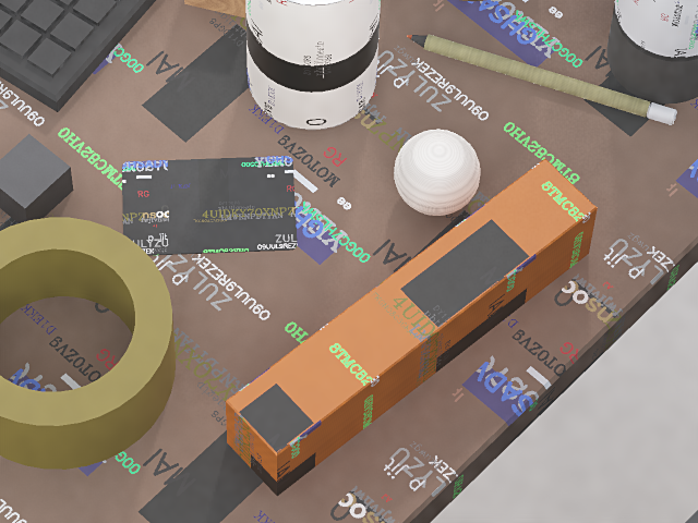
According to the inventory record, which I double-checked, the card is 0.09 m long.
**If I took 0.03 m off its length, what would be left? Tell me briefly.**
That comes to 0.06 m.

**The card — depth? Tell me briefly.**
It's 1.55 m away.

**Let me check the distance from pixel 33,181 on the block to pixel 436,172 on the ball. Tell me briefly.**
I get 0.21 m.

